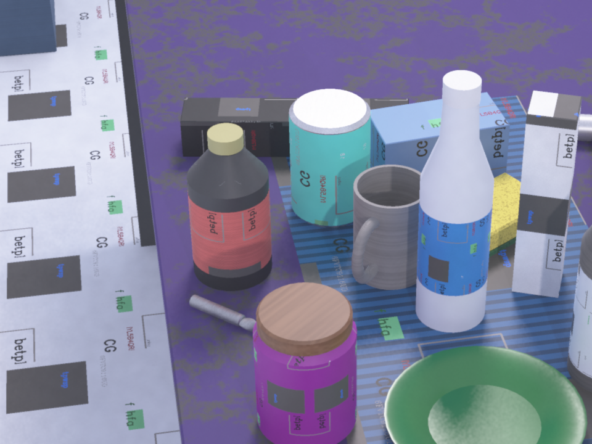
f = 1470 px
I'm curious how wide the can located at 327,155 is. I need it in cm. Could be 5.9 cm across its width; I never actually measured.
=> Approx. 7.3 cm
